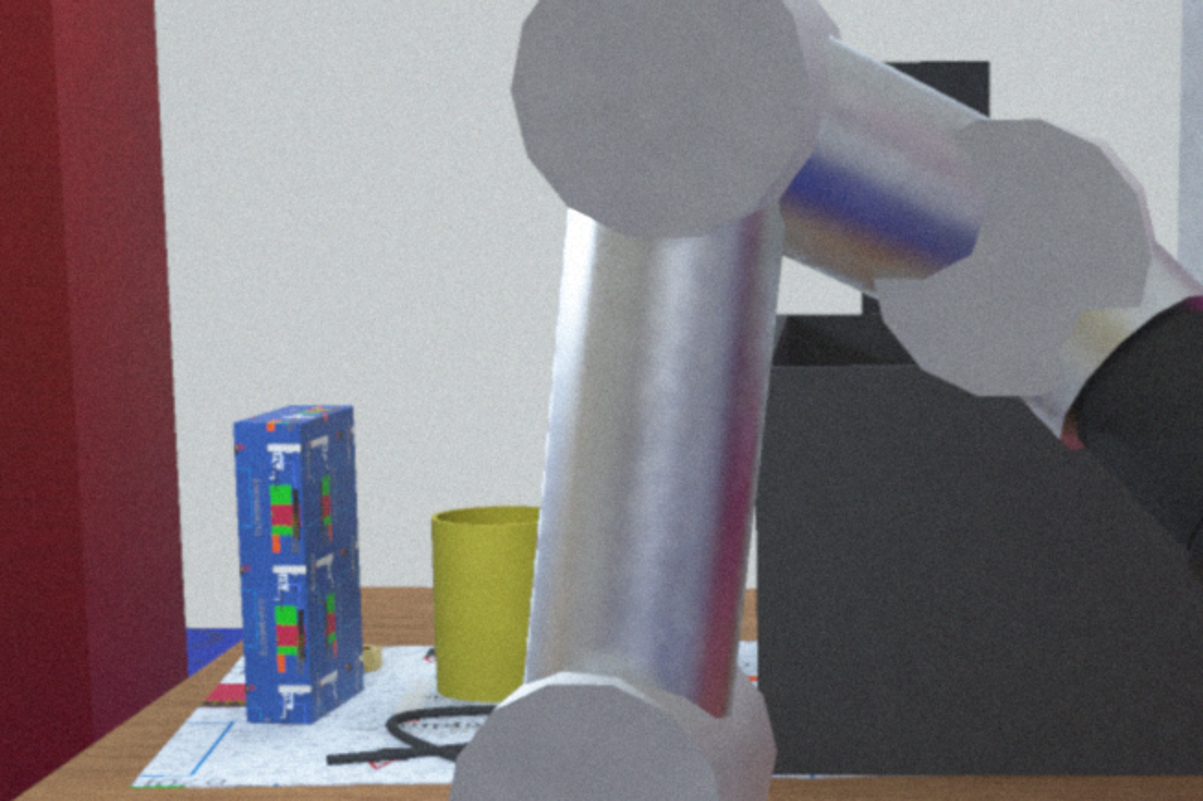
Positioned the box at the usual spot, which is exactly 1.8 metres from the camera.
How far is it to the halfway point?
0.9 metres.
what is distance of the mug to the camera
About 1.87 metres.
